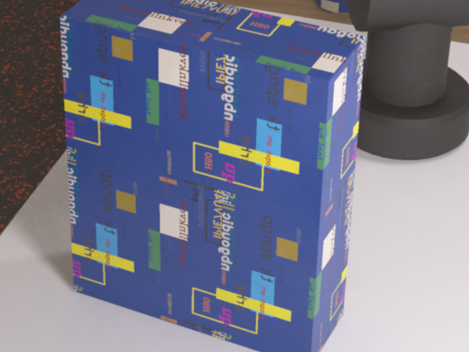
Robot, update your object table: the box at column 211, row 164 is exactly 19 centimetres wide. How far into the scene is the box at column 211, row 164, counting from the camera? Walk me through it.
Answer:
Real span ≈ 19.0 cm (your figure)
Edges: (68, 161), (353, 184)
Span in pixels = √((353 − 68)² + (184 − 161)²) = 286 px
Focal length ≈ 1370 px
Depth = focal length × real span / span in pixels = 1370 × 19.0 / 286 = 91.0 cm
